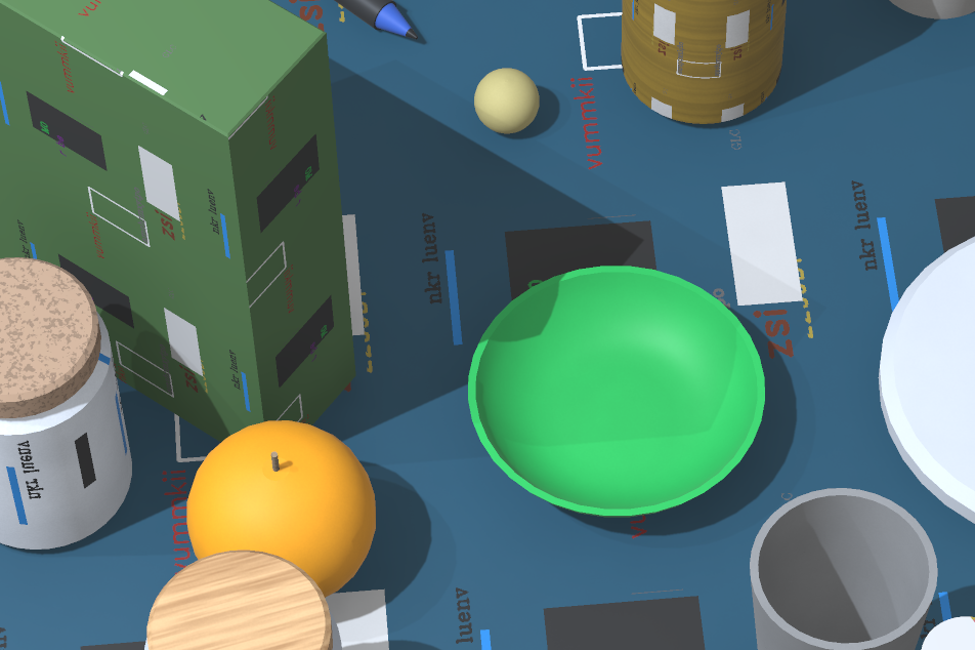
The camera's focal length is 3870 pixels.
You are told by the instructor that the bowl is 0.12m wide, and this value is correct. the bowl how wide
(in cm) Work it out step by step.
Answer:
Physical size = 12.0 cm (from the question)
Answer: 12.0 cm
